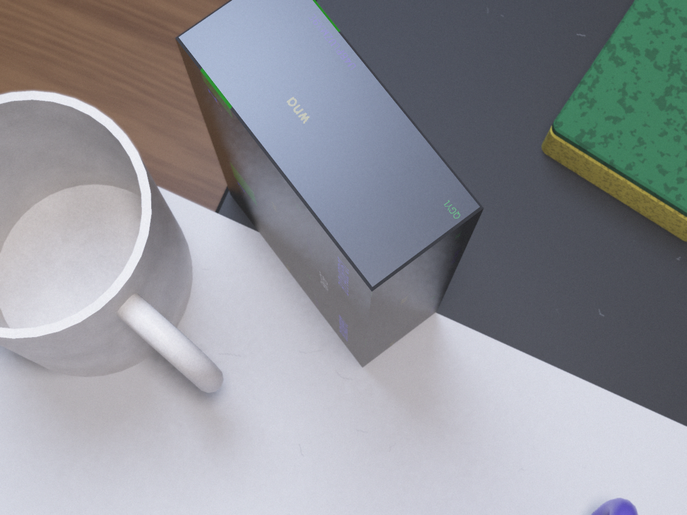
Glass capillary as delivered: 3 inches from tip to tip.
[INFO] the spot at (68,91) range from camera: 45.8 inches.
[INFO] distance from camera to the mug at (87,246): 18.3 inches.
